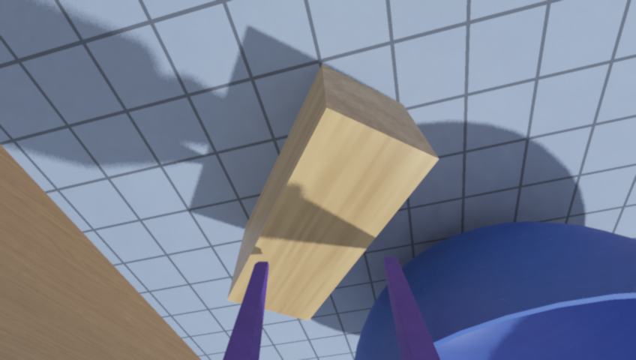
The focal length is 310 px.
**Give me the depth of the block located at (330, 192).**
11.3cm.

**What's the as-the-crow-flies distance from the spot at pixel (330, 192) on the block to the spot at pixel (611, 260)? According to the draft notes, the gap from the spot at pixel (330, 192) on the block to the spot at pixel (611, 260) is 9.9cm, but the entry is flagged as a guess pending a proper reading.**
10.5cm.

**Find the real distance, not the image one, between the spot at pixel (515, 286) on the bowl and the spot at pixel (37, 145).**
22.5cm.

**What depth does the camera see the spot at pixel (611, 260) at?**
11.3cm.

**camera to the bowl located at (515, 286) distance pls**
11.3cm.

